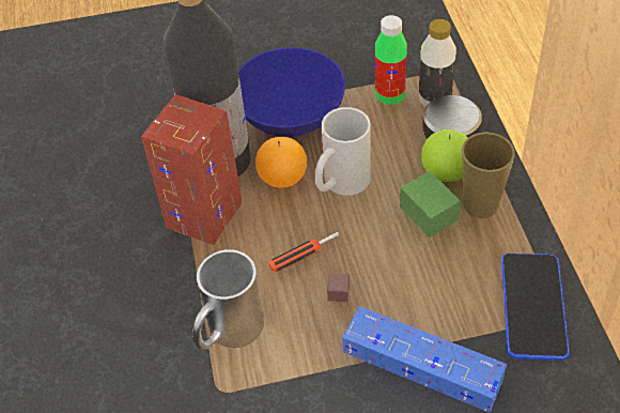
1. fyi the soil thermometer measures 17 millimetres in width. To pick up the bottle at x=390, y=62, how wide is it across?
It's about 44 millimetres across.
